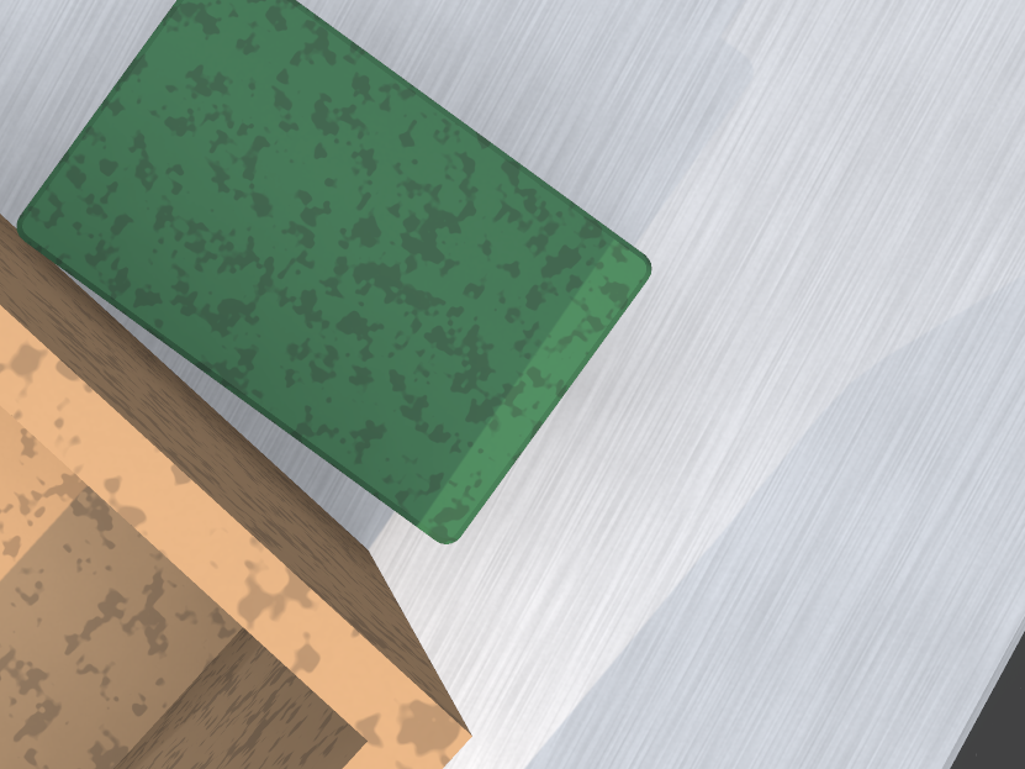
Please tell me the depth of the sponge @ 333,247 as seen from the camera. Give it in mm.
Along the camera's viewing axis, the sponge @ 333,247 is 359 millimeters out.

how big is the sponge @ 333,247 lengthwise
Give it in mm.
The true length of the sponge @ 333,247, not its pixel size, is 85 millimeters.

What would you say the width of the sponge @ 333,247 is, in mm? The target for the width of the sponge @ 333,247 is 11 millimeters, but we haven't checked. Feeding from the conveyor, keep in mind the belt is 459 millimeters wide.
The width of the sponge @ 333,247 is 55 millimeters.

